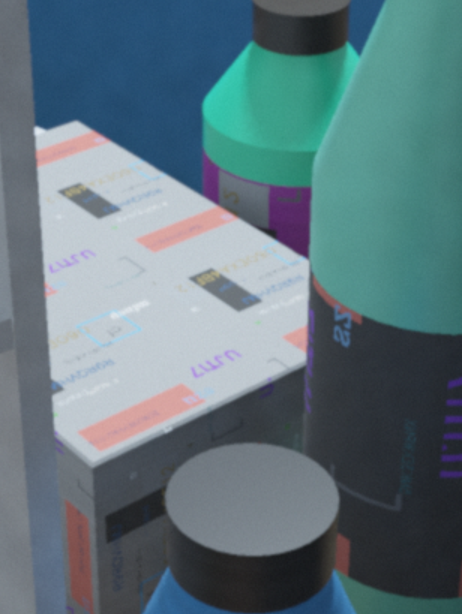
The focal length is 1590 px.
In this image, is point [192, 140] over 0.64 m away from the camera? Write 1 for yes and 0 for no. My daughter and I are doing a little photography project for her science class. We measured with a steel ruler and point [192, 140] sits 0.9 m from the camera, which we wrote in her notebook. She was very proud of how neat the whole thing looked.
1
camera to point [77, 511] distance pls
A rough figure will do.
0.4 m
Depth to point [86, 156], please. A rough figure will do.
0.51 m
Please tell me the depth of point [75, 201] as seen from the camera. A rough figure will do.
0.49 m
